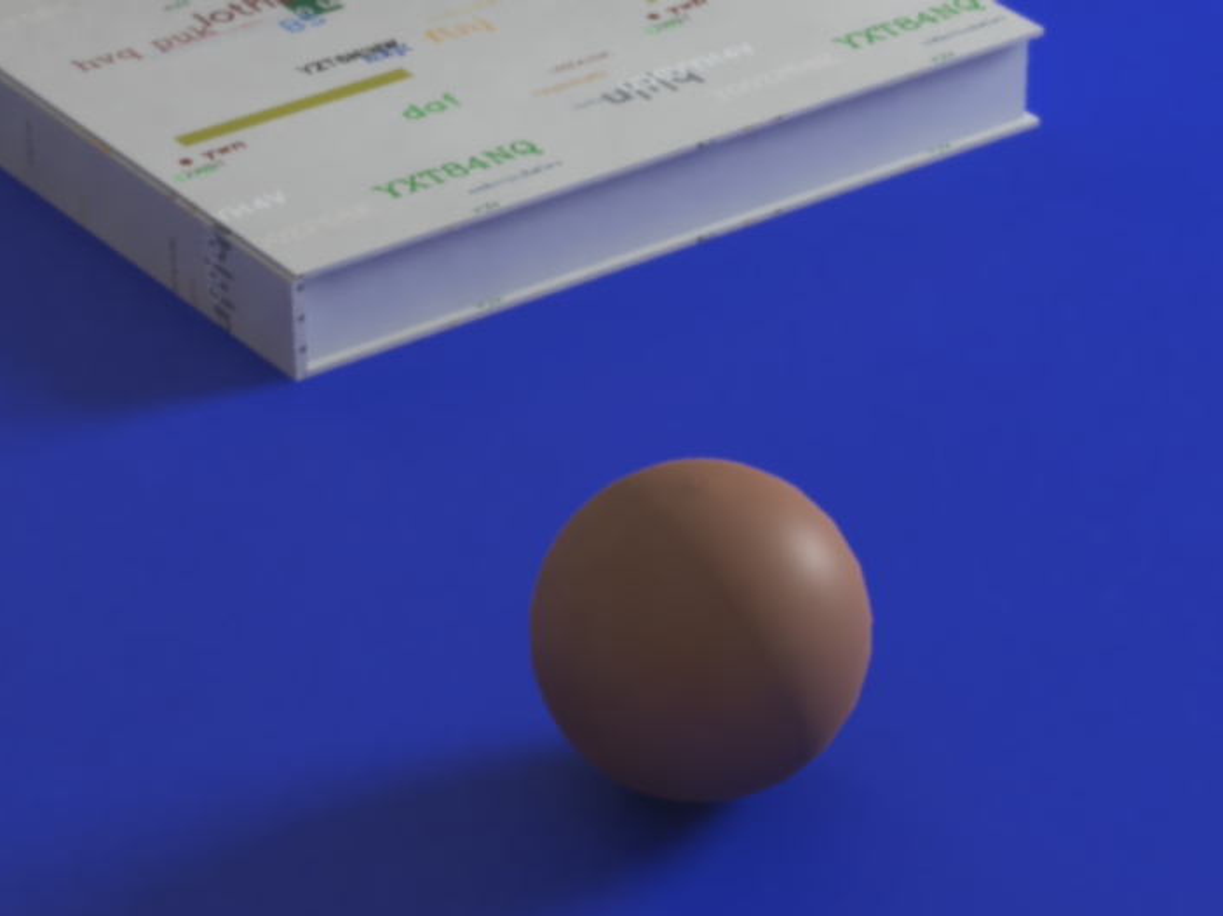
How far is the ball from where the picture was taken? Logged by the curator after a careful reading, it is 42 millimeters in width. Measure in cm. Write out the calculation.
Physical span ≈ 4.2 cm (from the question)
Edges: (578, 509), (820, 751)
Span in the image = √((820 - 578)² + (751 - 509)²) = 342 px
Focal length ≈ 4770 px
Distance from the camera = focal length × physical span / span in the image = 4770 × 4.2 / 342 = 58.6 cm
